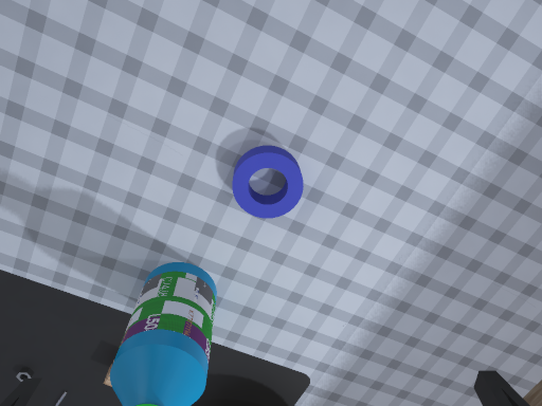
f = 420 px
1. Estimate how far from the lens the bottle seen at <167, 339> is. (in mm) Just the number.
294
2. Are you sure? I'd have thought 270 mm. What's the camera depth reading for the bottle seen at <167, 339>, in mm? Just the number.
294
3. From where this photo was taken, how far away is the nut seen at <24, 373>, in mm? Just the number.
422
